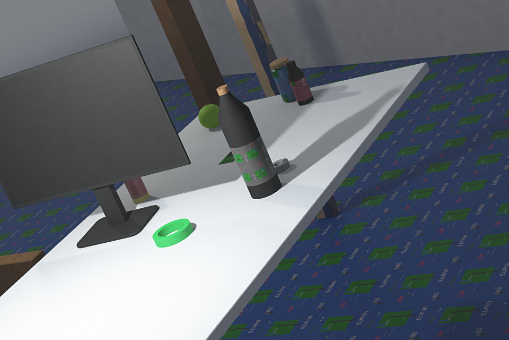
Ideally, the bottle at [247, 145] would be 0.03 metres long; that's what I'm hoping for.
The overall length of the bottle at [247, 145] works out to 0.32 metres.
